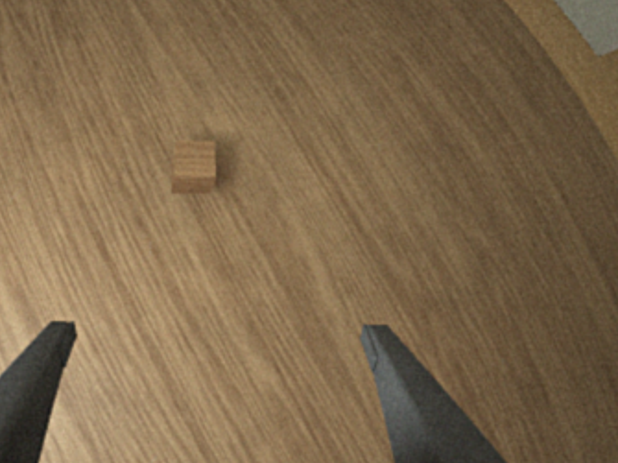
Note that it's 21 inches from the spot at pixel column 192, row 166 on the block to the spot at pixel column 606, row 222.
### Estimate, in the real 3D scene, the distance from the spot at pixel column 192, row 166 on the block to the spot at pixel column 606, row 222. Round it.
21 inches

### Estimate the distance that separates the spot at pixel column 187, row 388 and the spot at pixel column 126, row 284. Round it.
4 inches

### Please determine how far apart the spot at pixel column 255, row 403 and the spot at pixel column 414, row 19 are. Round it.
19 inches

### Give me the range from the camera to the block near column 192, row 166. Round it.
15 inches

